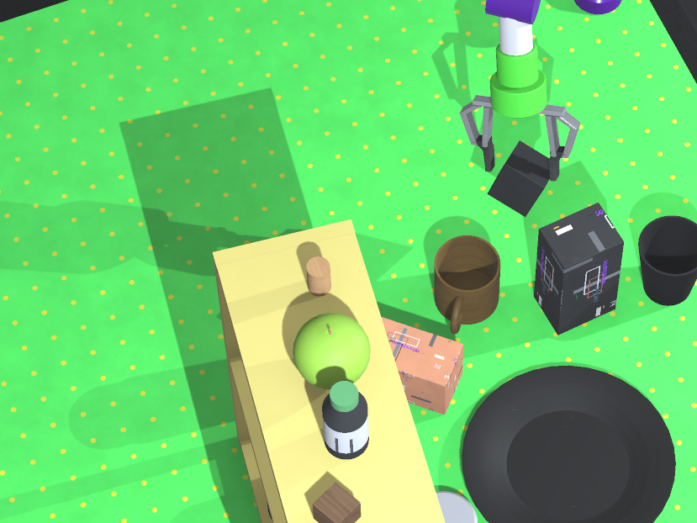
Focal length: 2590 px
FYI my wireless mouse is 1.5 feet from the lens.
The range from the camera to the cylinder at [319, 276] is 9 feet.
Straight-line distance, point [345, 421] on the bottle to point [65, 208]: 3 feet.
